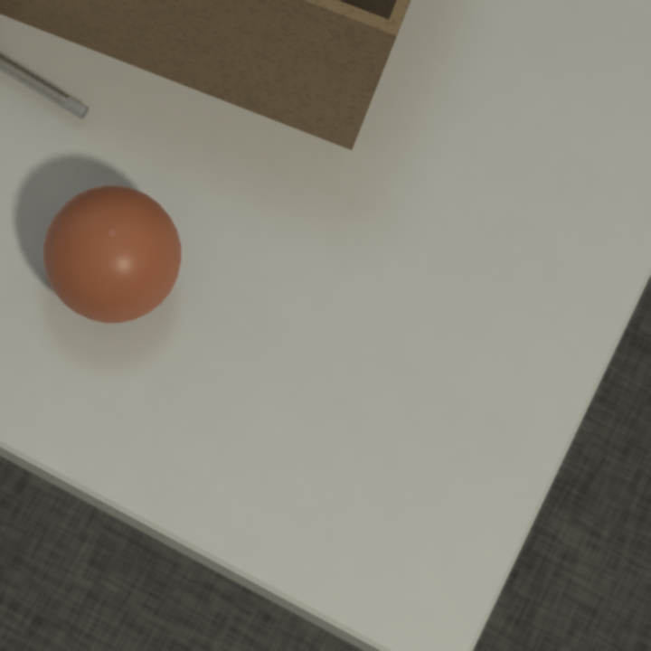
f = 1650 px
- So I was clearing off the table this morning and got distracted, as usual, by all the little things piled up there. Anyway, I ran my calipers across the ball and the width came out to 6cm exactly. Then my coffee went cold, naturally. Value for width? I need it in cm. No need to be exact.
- 6cm
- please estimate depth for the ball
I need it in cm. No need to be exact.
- That's 71cm.
